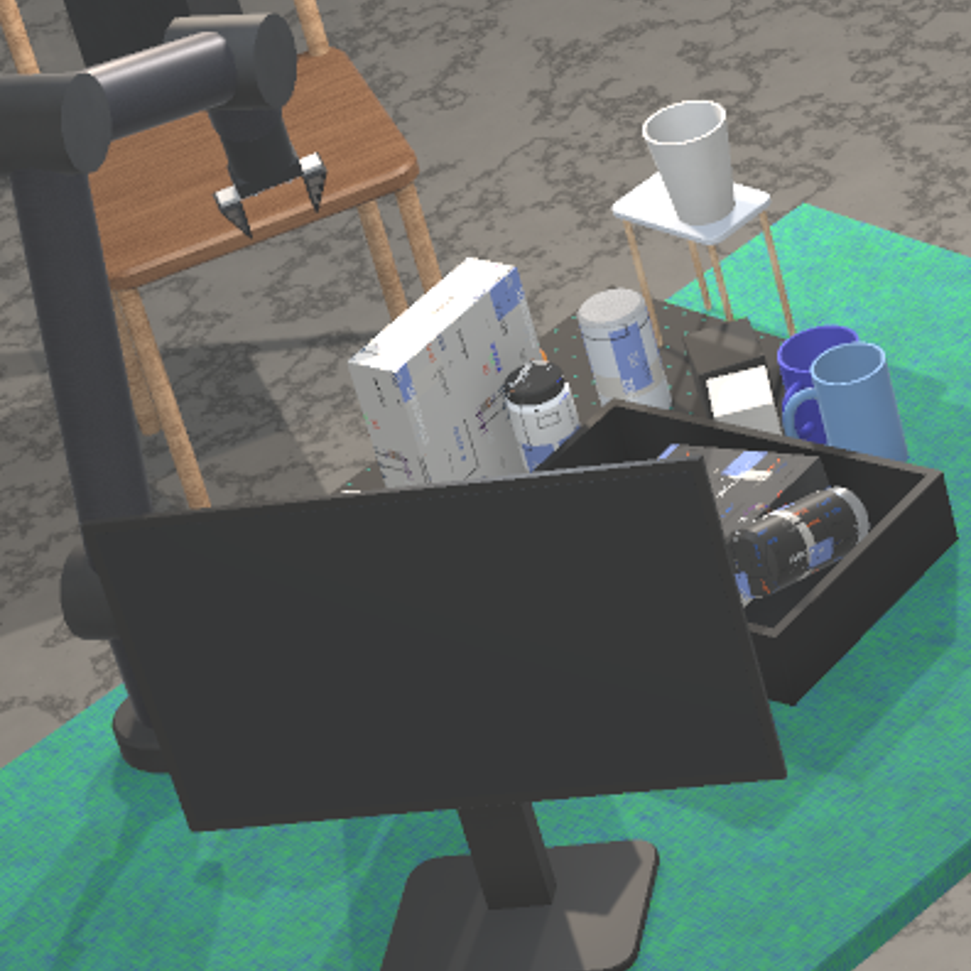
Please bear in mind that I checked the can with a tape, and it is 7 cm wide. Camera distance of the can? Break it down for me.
True span = 7.0 cm, as given
Endpoints: (589, 362), (655, 344)
Span in pixels = √((655 − 589)² + (362 − 344)²) = 68 px
Focal length ≈ 4680 px
Depth = focal length × true span / span in pixels = 4680 × 7.0 / 68 = 481.8 cm
